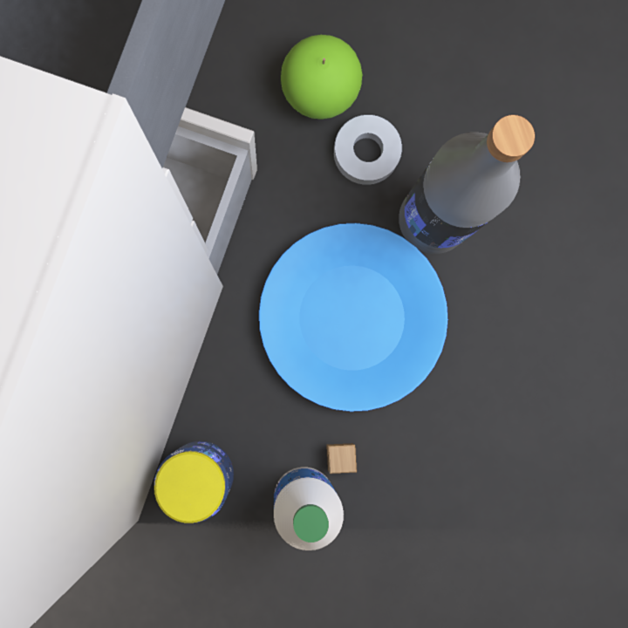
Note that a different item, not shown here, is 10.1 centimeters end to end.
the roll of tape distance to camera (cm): 89.2
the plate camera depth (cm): 89
